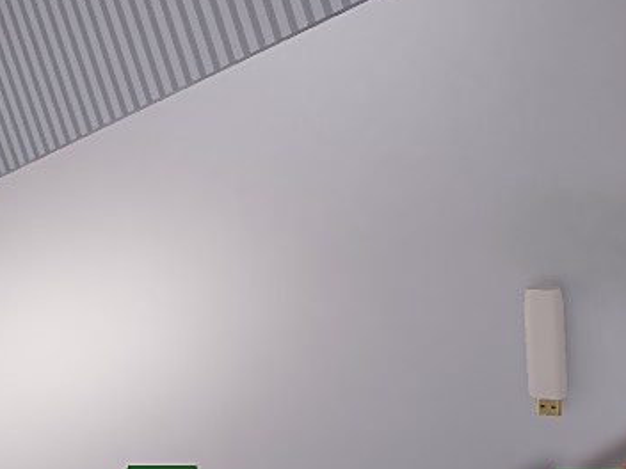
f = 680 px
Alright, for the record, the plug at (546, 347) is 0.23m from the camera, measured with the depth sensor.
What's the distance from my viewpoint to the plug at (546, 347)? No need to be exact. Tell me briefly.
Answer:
Depth: 0.23m.
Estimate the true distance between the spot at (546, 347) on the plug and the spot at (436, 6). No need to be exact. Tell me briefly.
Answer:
Straight line: 0.12m.
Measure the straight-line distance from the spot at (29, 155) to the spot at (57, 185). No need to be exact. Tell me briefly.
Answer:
1.5m
